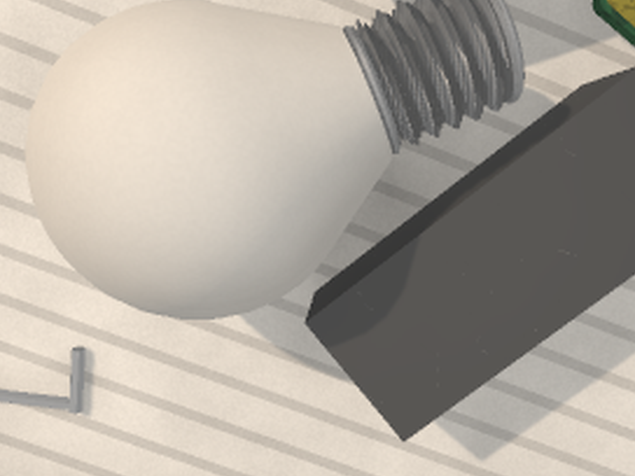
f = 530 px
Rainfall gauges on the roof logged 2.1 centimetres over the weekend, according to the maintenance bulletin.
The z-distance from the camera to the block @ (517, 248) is 10.4 centimetres.
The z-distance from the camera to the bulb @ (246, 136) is 7.8 centimetres.
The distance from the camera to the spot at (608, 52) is 12.3 centimetres.
